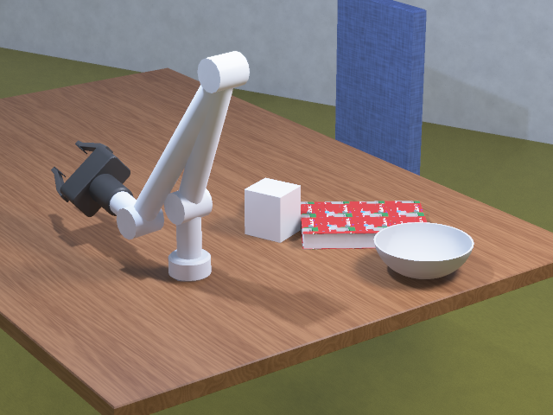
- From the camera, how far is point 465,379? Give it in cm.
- 317 centimeters
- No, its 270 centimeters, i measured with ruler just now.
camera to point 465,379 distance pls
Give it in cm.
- 270 centimeters
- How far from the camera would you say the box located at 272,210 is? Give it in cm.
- 201 centimeters
